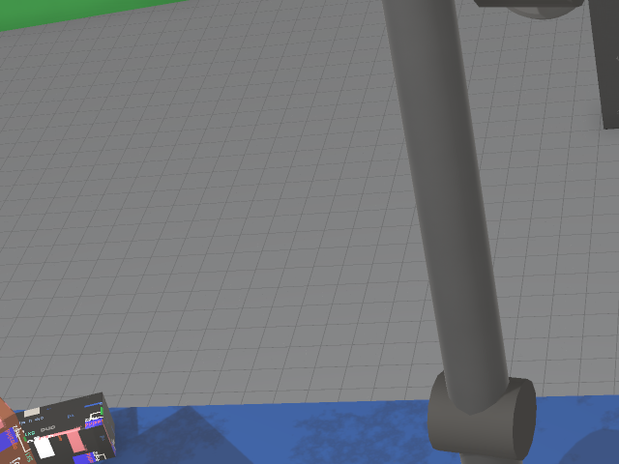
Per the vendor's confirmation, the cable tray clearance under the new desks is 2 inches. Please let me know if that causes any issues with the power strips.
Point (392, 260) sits 113 inches from the camera.
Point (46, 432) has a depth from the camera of 54.2 inches.
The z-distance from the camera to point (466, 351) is 43.5 inches.
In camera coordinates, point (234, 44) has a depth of 144.1 inches.
